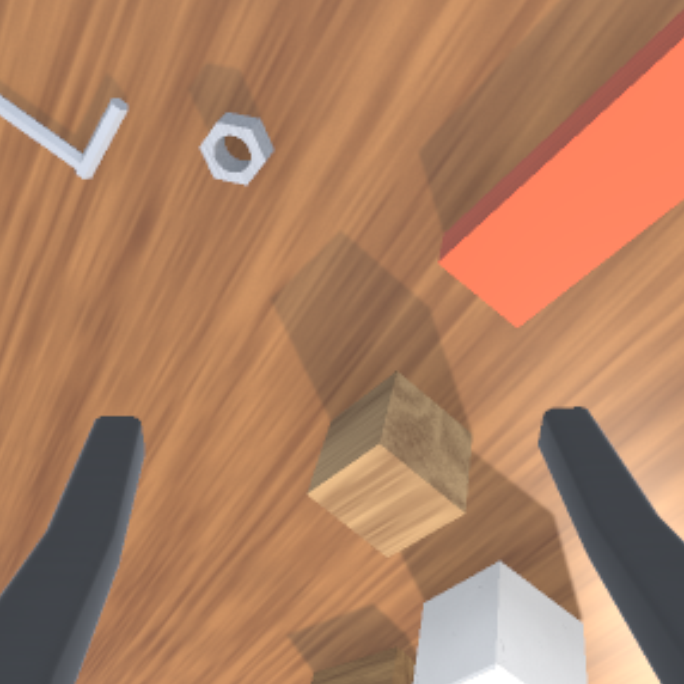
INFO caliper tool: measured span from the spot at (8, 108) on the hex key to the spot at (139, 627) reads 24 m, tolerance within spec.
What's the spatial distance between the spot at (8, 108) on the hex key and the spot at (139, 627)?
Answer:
That 24 m doesn't fit this picture. I'd estimate 24.5 centimeters.
